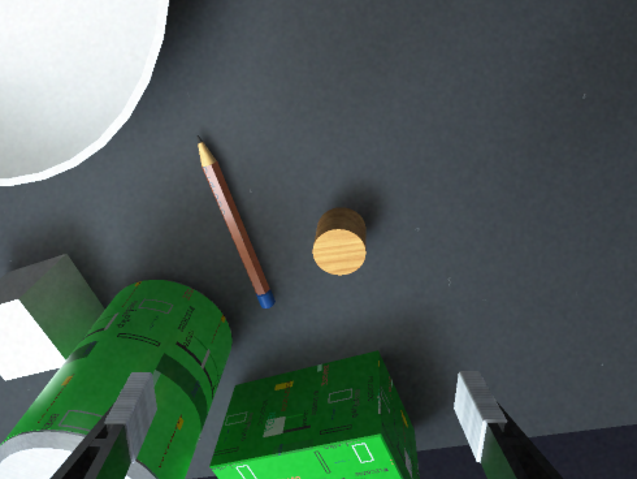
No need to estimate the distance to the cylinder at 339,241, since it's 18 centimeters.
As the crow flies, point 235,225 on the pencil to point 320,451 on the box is 9.7 centimeters.
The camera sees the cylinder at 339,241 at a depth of 18 centimeters.
